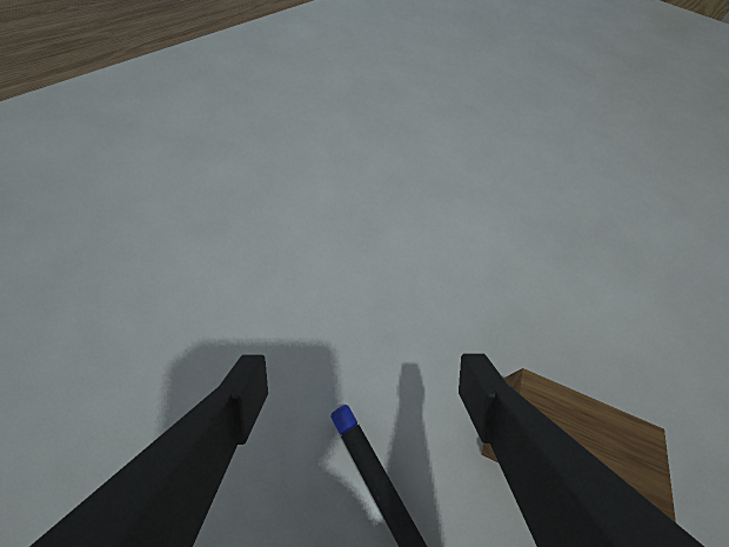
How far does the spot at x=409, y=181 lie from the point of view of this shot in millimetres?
229mm
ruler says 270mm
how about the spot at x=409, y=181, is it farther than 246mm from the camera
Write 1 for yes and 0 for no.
1
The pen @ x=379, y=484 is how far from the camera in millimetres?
143mm
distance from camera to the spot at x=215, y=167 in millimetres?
250mm
